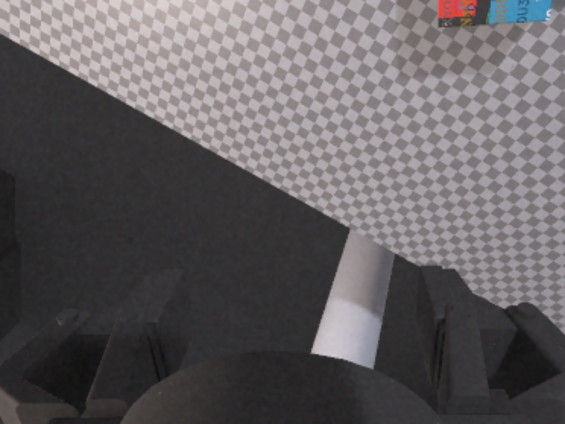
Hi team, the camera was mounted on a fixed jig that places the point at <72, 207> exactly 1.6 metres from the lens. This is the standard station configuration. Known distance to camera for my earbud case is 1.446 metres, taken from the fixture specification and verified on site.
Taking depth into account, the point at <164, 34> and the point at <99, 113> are 1.101 metres apart.
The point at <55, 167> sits 1.505 metres from the camera.
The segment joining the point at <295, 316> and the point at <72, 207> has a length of 0.84 metres.
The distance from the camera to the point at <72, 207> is 1.6 metres.
